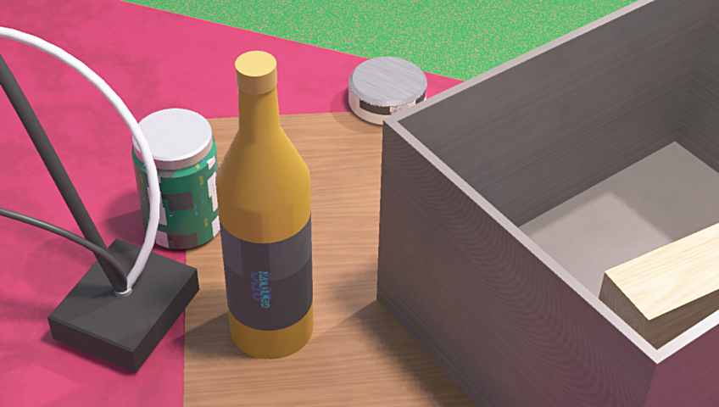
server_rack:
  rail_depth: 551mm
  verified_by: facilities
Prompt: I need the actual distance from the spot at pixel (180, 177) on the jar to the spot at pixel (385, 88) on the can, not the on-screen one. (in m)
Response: 0.292 m.

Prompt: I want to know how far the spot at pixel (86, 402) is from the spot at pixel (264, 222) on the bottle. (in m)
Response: 0.24 m.

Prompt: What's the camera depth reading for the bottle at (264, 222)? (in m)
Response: 0.917 m.

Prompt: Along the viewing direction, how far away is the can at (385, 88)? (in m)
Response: 1.257 m.

